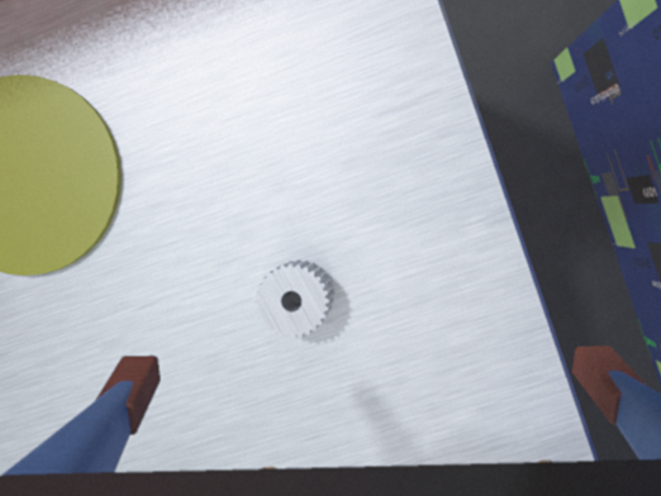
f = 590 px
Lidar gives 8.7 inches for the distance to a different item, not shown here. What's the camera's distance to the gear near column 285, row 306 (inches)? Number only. 9.5
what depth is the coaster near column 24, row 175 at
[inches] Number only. 10.4
